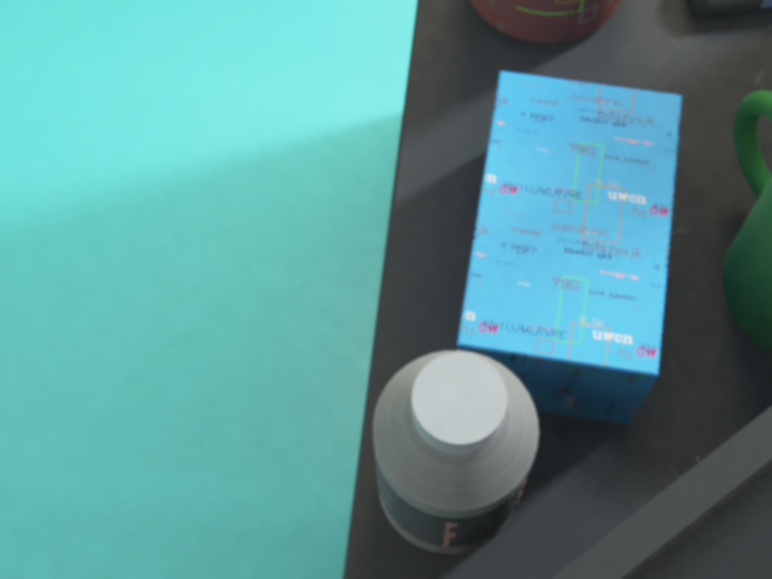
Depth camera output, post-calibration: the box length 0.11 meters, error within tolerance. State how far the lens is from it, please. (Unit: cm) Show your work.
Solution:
Actual span ≈ 11.0 cm (your figure)
Edge pixels: (549, 412), (596, 85)
Apparent span = √((596 − 549)² + (412 − 85)²) = 330 px
Focal length ≈ 1180 px
Distance = focal length × actual span ÷ apparent span = 1180 × 11.0 ÷ 330 = 39.3 cm
